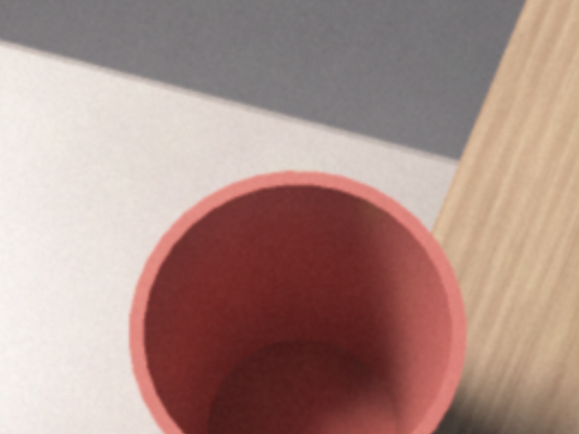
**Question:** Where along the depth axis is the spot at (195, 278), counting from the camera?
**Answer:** Approximately 858 millimeters.

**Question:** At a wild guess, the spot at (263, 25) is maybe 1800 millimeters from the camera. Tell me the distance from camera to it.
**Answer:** Approximately 1645 millimeters.

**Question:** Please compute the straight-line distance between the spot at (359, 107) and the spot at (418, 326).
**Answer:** Approximately 772 millimeters.

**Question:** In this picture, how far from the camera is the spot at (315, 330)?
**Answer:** Approximately 914 millimeters.

